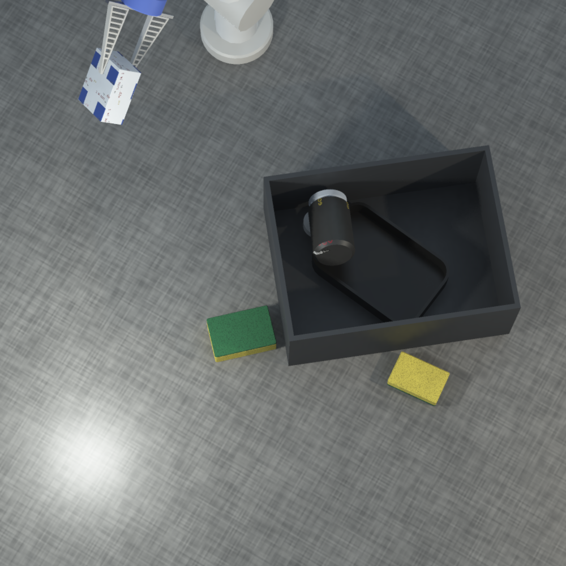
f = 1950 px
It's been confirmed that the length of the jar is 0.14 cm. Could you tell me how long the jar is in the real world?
It looks closer to 0.14 meters, so I'd double-check that 0.14 cm.
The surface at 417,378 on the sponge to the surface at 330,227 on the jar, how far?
around 0.31 meters
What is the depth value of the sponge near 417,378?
around 3.44 meters
